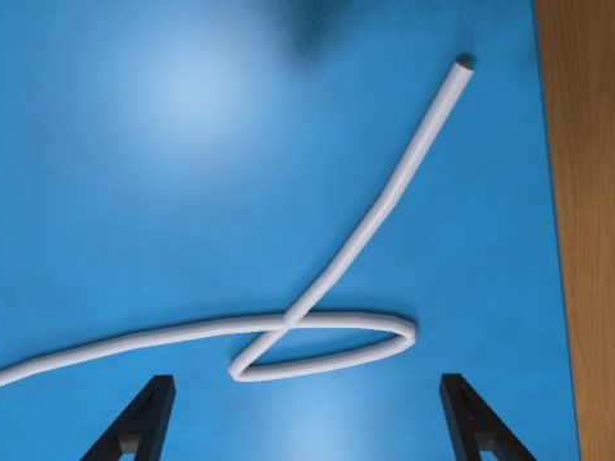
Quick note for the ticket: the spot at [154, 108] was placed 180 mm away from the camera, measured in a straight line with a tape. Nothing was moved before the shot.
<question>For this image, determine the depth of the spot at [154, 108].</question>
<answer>180 mm</answer>
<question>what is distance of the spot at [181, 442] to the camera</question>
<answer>~291 mm</answer>
